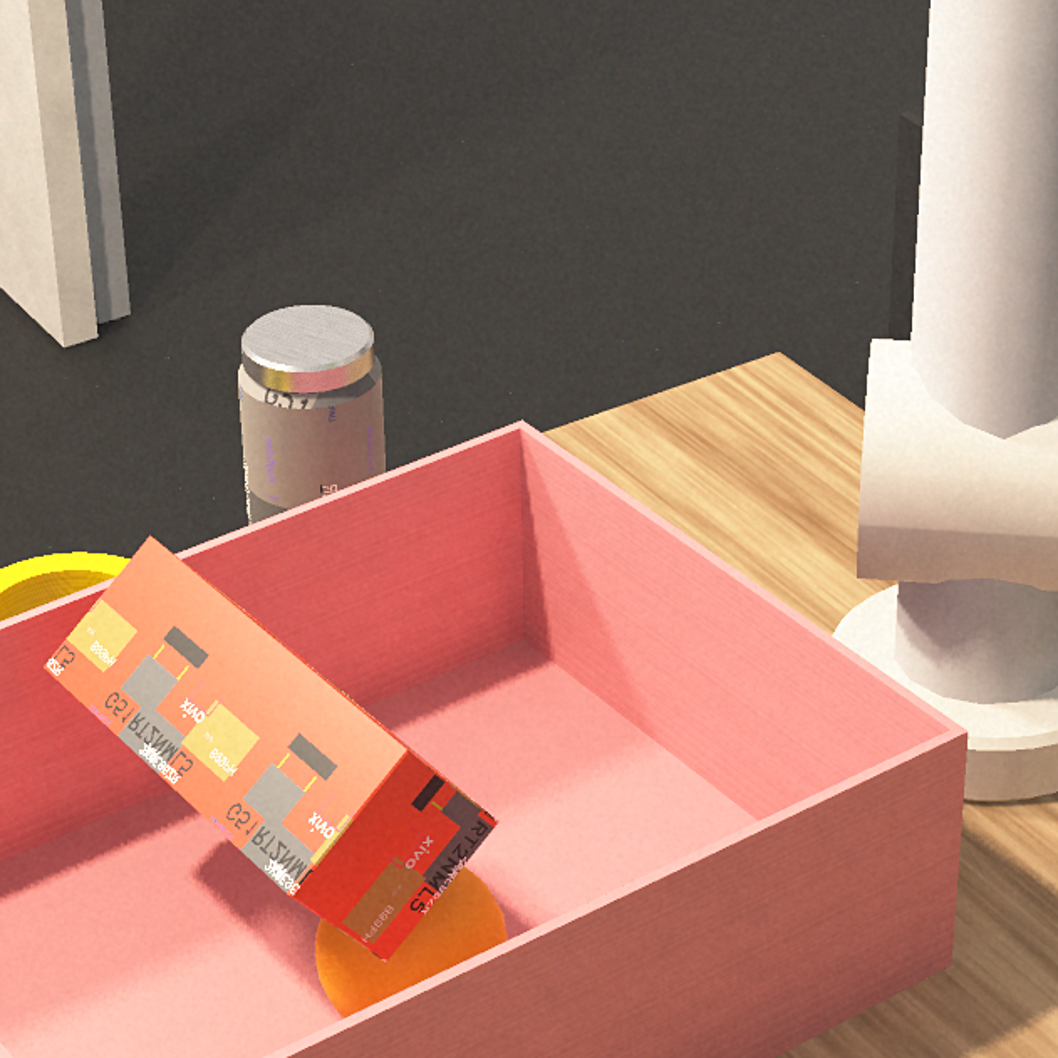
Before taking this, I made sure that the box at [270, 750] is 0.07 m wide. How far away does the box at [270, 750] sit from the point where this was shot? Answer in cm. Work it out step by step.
Real size = 7.0 cm, as given
Edges: (208, 821), (326, 679)
Apparent size = √((326 - 208)² + (821 - 679)²) = 185 px
Focal length ≈ 3310 px
Distance from the camera = focal length × real size / apparent size = 3310 × 7.0 / 185 = 125.2 cm
